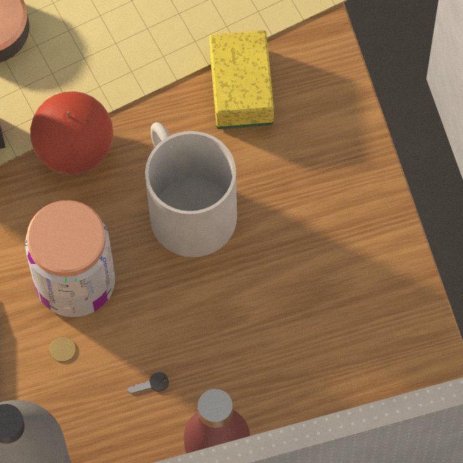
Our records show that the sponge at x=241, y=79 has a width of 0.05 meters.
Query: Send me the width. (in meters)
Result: 0.05 meters.
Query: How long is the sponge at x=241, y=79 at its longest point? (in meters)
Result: Approx. 0.08 meters.
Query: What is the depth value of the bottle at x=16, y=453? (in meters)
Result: Approx. 1.65 meters.
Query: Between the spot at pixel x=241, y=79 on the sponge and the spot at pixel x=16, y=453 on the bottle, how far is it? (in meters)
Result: Approx. 0.47 meters.
